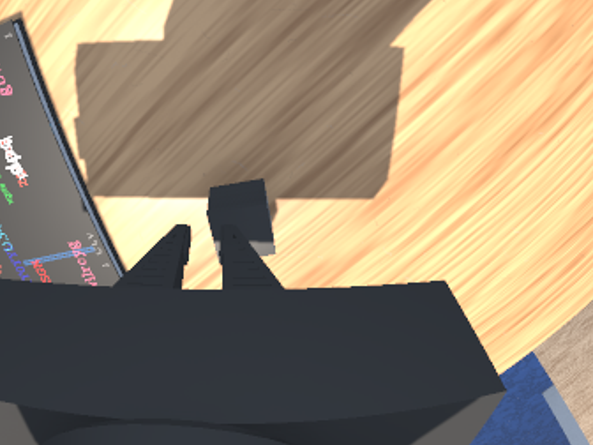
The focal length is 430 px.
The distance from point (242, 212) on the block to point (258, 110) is 42mm.
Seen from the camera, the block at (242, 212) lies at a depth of 165mm.
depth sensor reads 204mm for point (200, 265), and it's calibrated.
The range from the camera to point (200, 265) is 204mm.
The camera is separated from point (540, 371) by 1459mm.
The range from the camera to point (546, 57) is 172mm.
